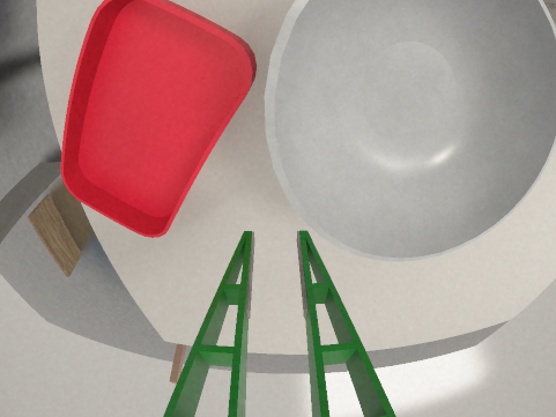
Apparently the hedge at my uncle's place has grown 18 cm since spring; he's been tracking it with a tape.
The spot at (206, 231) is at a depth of 17.3 cm.
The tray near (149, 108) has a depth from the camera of 11.3 cm.
